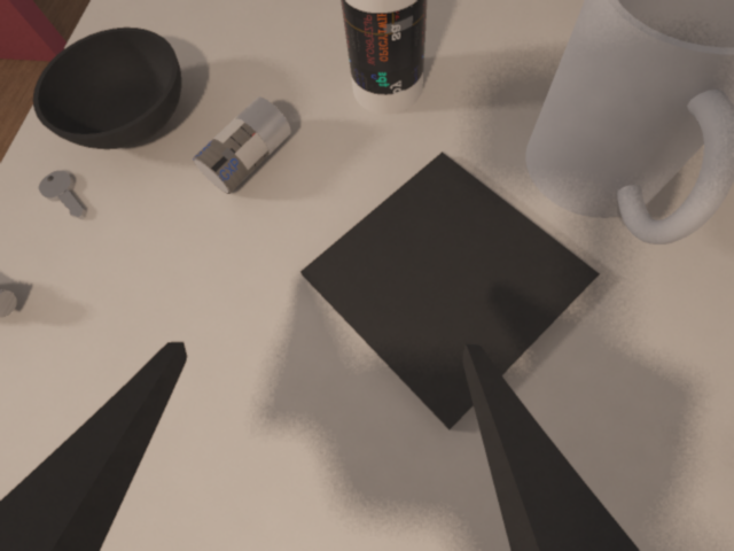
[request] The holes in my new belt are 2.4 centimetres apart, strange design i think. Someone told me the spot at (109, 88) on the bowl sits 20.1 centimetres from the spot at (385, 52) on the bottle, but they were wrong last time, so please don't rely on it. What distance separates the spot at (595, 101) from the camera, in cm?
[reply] 17.1 centimetres
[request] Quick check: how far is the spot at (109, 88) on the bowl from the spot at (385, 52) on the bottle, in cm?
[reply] 18.2 centimetres
